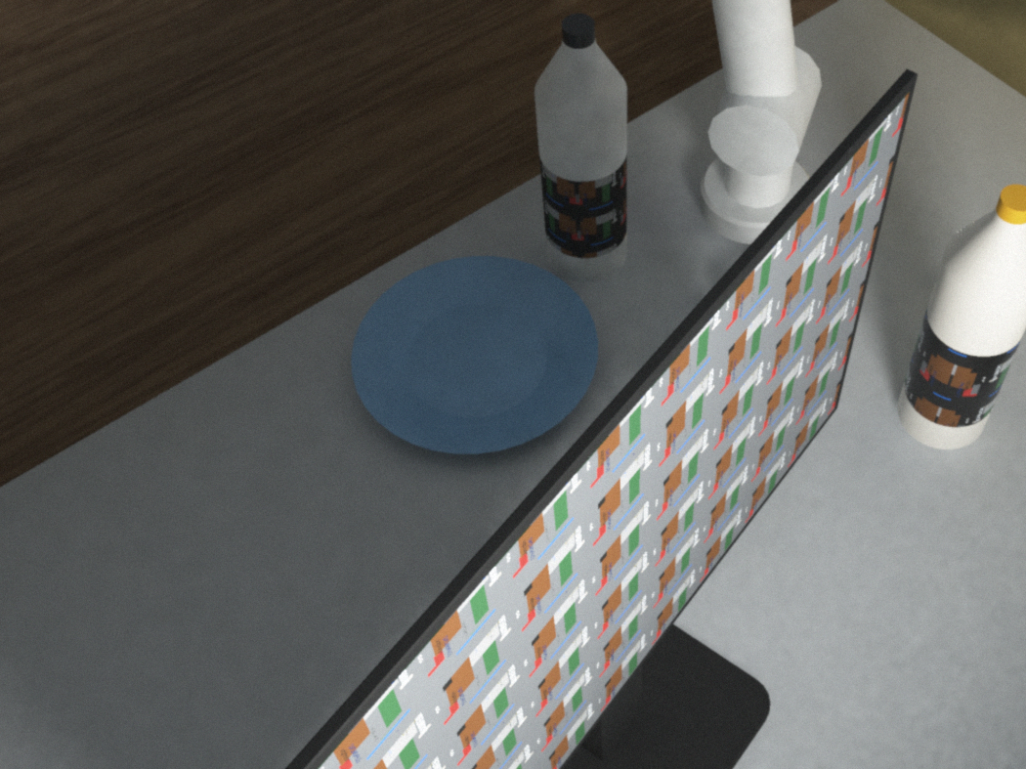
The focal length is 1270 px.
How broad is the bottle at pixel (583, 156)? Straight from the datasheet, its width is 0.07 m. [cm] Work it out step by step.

Physical size ≈ 7.0 cm (your figure)
So the width is 7.0 cm.
